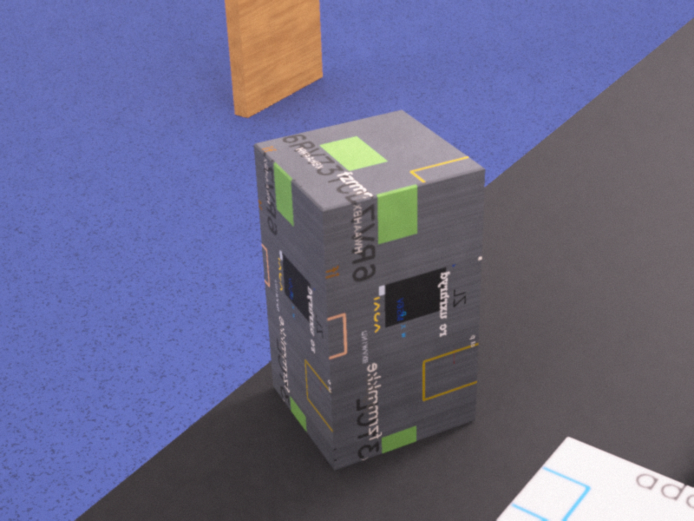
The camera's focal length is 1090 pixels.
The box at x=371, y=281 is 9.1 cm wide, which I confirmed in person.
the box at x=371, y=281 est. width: 9.1 cm.
